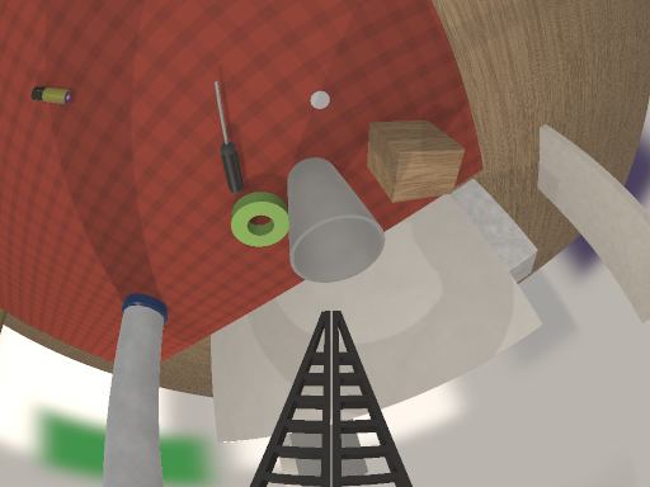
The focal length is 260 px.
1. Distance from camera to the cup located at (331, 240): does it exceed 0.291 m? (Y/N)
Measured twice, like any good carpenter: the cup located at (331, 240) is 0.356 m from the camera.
Y
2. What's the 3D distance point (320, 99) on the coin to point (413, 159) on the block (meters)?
0.137 m
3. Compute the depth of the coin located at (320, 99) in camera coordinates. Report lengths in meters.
0.294 m
